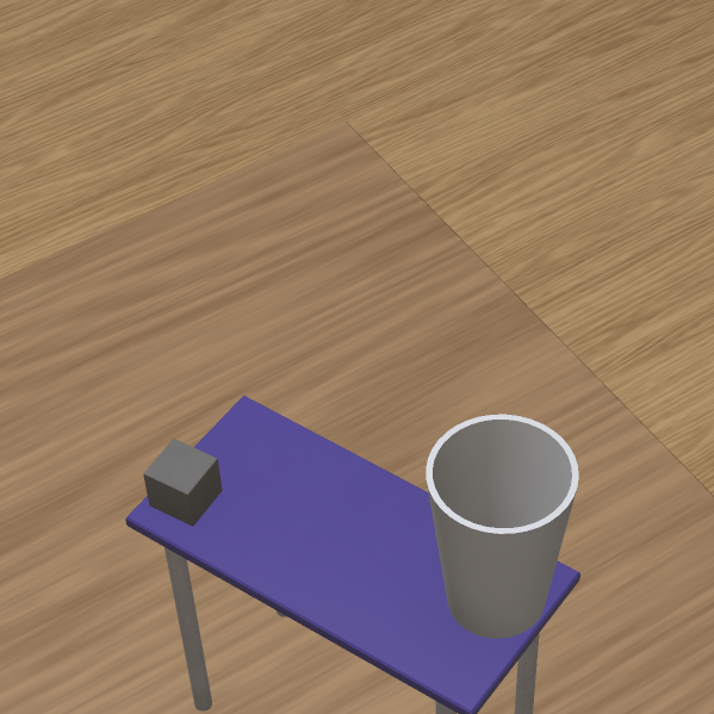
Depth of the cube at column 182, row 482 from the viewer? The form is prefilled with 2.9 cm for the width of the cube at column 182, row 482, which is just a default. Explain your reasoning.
True span ~ 3.7 cm
Opposite edges: (150, 465), (215, 498)
Span in the image = sqrt((215 - 150)**2 + (498 - 465)**2) = 73 px
Focal length ~ 1910 px
Depth = focal length * true span / span in the image = 1910 * 3.7 / 73 = 96.8 cm
